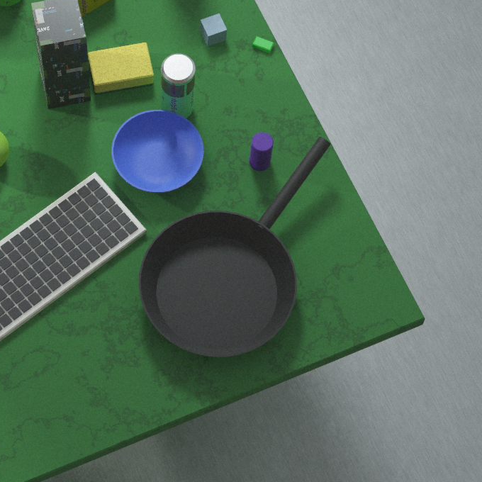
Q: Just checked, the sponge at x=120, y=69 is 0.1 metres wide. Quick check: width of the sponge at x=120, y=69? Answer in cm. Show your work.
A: Physical size = 10.0 cm (given)
So the width is 10.0 cm.
